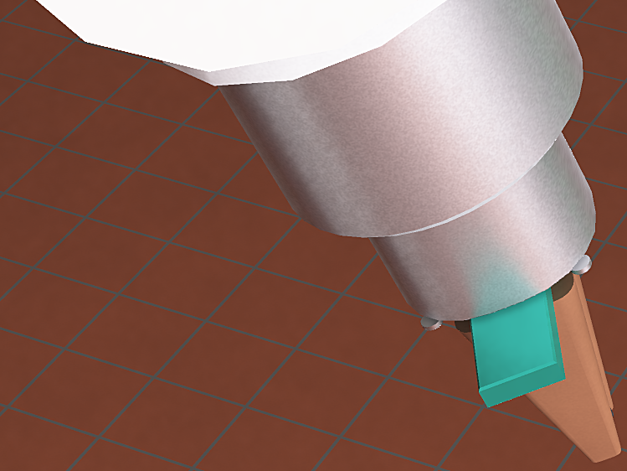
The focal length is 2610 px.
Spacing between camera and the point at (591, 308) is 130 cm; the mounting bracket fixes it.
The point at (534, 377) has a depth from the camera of 57 cm.
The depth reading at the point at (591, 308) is 130 cm.
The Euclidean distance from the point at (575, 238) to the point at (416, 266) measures 4 cm.
